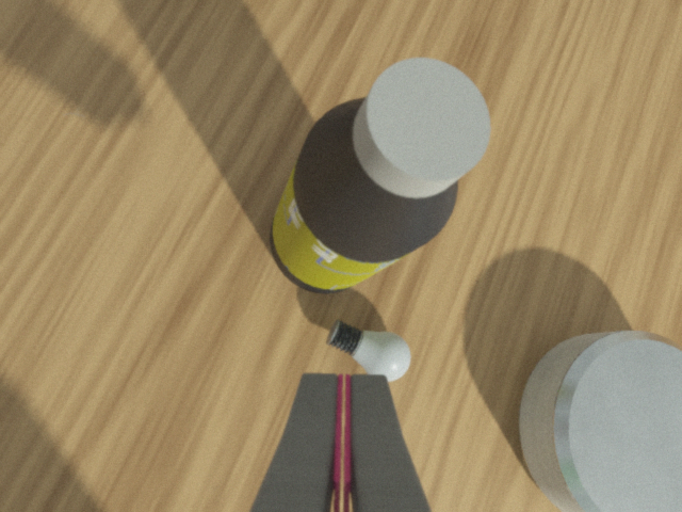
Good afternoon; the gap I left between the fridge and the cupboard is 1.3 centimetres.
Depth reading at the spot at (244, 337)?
23.4 centimetres
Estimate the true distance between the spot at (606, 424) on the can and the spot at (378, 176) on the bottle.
15.9 centimetres
